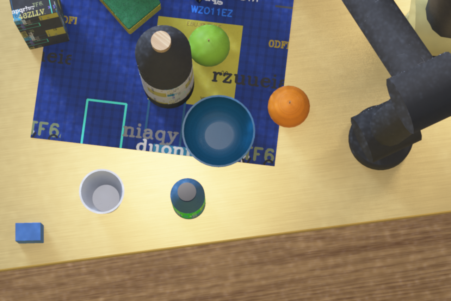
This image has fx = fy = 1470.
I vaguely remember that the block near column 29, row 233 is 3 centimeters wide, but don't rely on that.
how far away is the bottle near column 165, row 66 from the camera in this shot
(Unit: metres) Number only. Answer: 2.26
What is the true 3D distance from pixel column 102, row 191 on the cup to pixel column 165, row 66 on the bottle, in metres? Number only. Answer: 0.32
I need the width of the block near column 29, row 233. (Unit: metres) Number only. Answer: 0.05
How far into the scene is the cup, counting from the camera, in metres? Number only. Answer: 2.49
